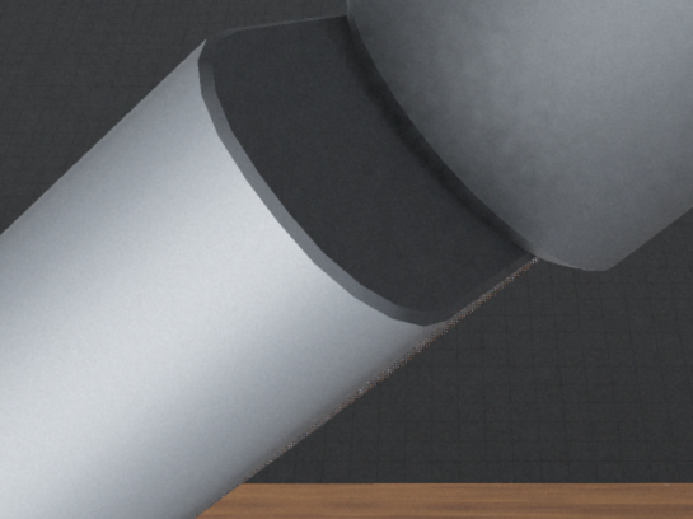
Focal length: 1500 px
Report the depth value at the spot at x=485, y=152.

The camera is 18.6 cm from the spot at x=485, y=152.

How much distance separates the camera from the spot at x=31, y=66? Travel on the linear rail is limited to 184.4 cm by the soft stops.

I'd say 282.5 cm.

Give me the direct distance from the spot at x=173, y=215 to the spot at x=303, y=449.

Somewhere around 191.3 cm.

